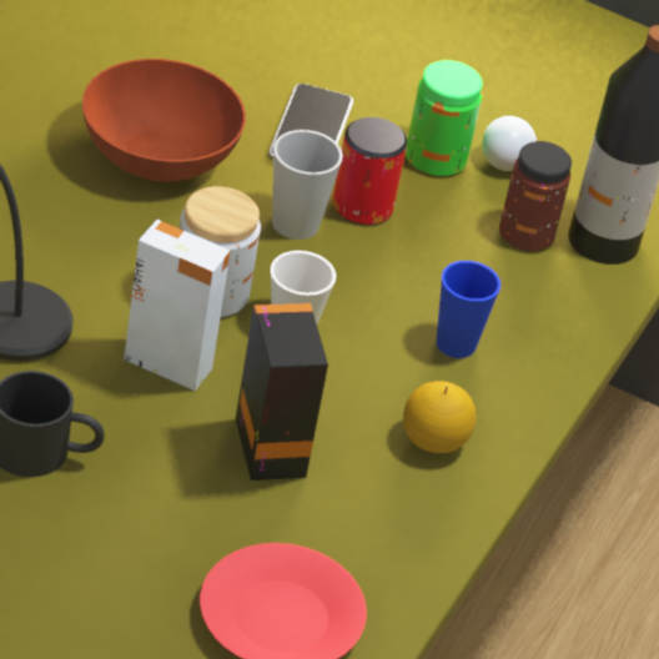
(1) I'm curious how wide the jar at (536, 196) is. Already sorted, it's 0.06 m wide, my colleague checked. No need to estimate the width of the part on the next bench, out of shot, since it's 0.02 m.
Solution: 0.06 m
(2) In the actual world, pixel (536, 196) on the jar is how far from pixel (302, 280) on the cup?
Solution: 0.27 m
